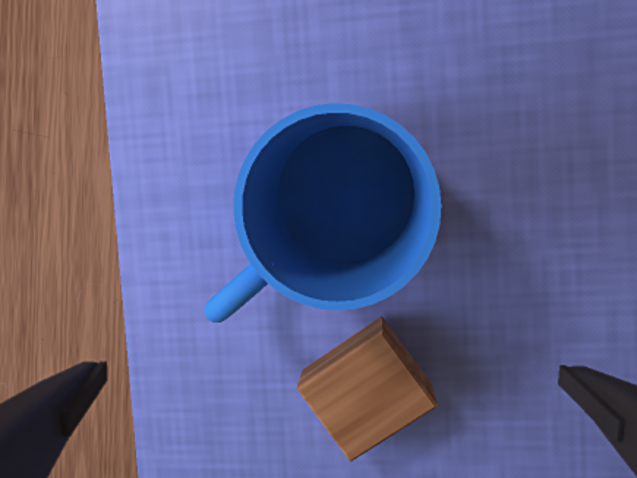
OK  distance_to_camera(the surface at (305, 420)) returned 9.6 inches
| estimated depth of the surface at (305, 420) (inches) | 9.6 |
